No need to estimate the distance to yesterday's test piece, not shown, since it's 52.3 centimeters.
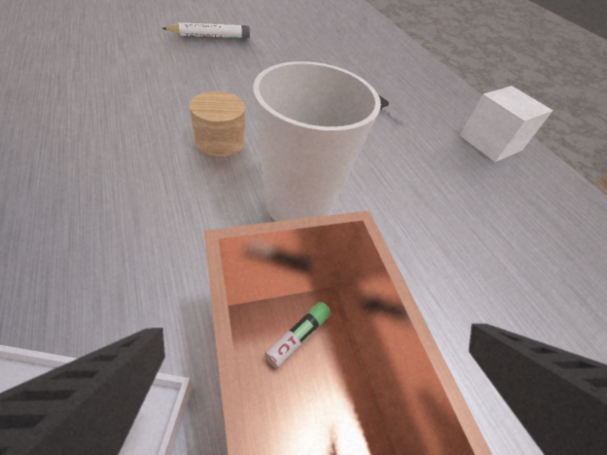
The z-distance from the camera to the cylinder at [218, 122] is 26.5 centimeters.
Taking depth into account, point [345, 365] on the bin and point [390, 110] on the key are 28.2 centimeters apart.
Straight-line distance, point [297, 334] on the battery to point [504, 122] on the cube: 27.9 centimeters.
